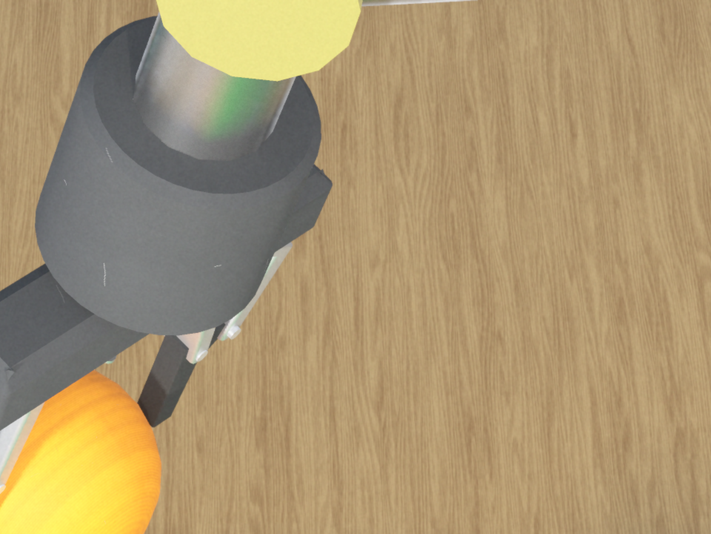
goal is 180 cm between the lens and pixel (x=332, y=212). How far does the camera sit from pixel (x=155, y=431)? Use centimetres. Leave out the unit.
266.4

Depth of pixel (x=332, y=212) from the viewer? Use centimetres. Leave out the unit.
285.8

